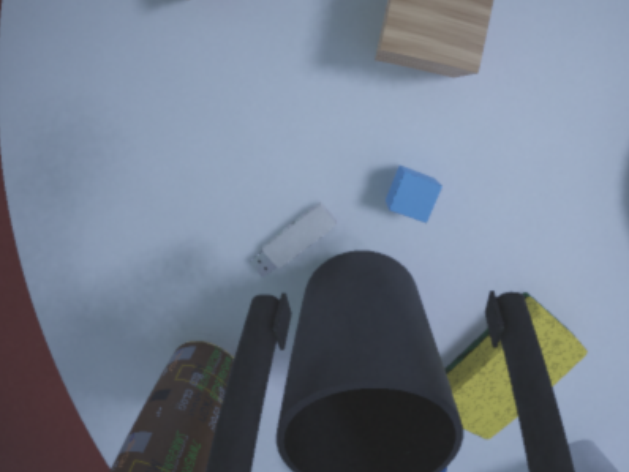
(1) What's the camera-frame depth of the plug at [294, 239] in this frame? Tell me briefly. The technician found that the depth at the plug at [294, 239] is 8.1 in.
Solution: The camera is 8.1 in from the plug at [294, 239].
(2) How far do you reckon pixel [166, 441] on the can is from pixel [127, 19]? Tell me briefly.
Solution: It comes to 8.7 in.
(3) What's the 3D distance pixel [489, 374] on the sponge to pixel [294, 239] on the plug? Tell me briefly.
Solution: Straight line: 5.6 in.
